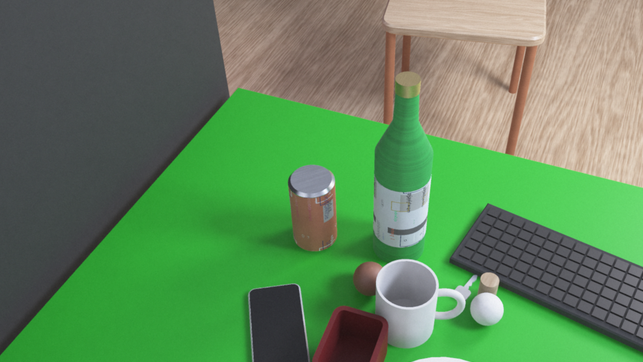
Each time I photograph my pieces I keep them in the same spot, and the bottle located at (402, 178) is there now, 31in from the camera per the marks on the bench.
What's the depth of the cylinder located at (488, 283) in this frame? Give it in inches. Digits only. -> 32.5
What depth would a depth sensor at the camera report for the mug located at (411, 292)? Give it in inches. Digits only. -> 33.2
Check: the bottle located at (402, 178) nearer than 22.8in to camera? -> No
